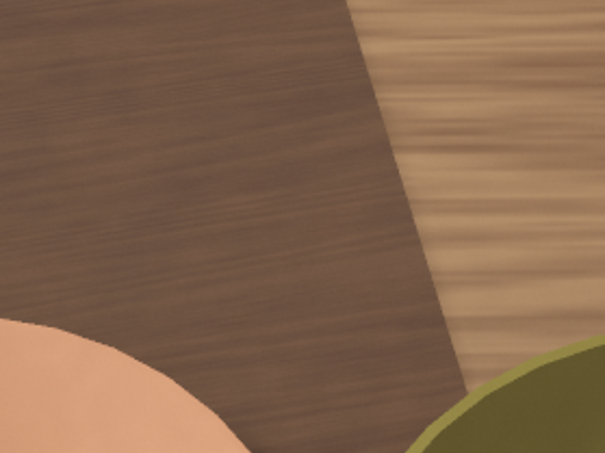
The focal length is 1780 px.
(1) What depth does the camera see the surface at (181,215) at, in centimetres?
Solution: 53 centimeters from the camera.
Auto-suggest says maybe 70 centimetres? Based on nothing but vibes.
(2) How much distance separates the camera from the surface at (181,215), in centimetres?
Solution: 53 centimeters, roughly.
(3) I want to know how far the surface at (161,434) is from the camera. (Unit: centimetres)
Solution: Around 46.2 centimeters.
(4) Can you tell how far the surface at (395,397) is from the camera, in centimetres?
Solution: Close to 48.9 centimeters.
